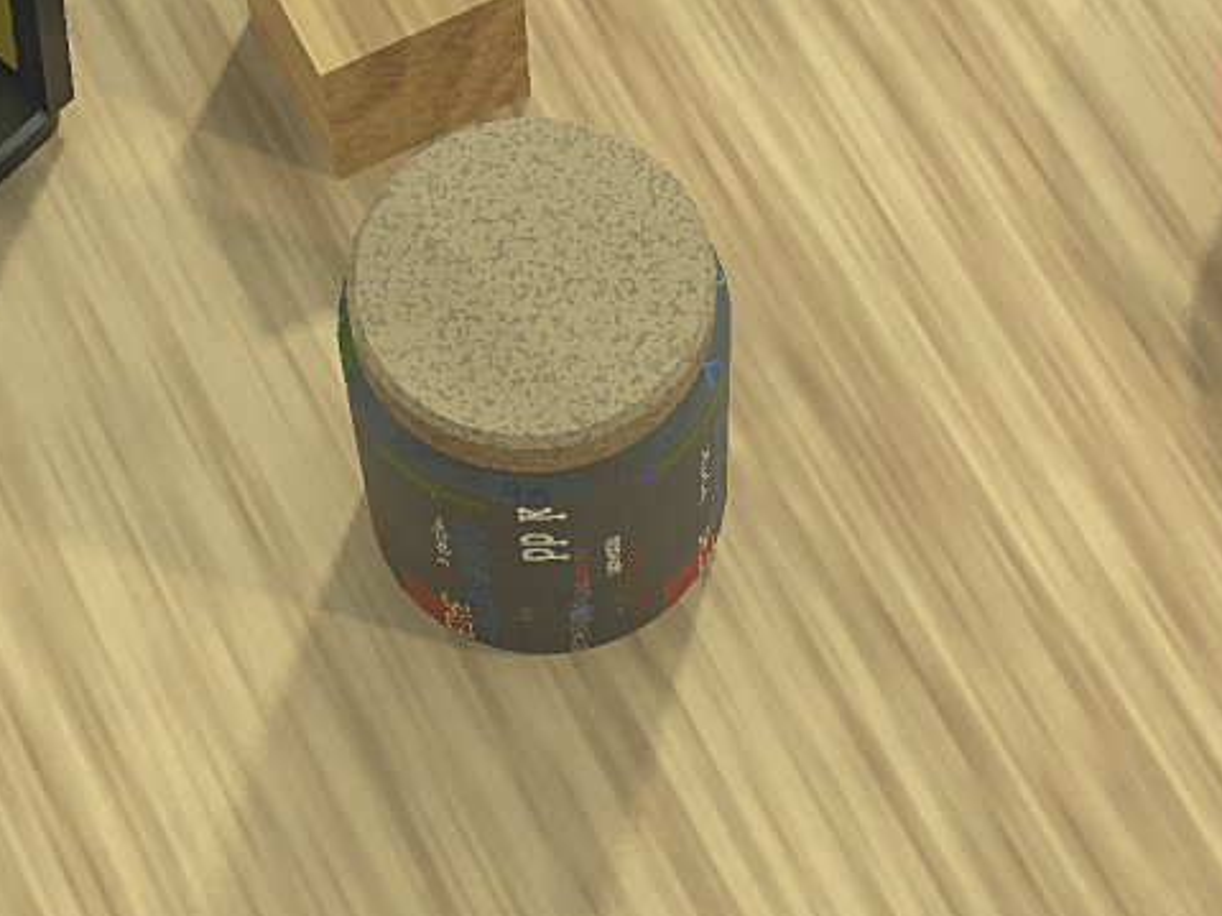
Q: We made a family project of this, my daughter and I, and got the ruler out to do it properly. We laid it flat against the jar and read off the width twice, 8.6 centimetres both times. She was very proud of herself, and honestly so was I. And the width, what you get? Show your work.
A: Actual size = 8.6 cm (given)
There's nothing to calculate: the width is 8.6 cm.
